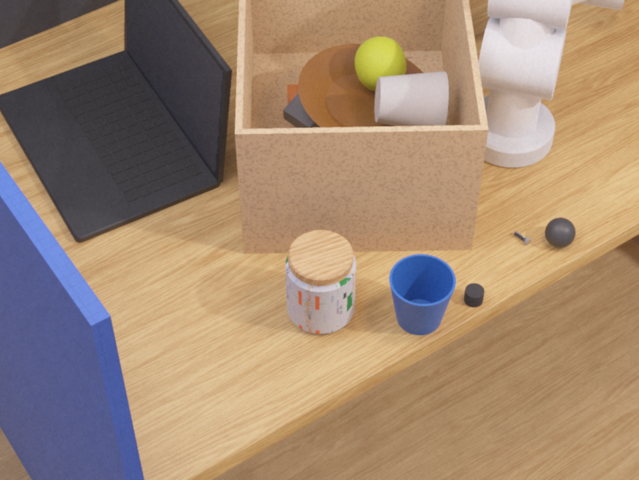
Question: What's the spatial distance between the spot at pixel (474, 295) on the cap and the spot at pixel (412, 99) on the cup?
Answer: Around 0.27 metres

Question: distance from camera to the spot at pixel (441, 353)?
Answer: Around 2.38 metres

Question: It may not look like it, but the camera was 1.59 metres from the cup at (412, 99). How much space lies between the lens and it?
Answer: 1.59 metres

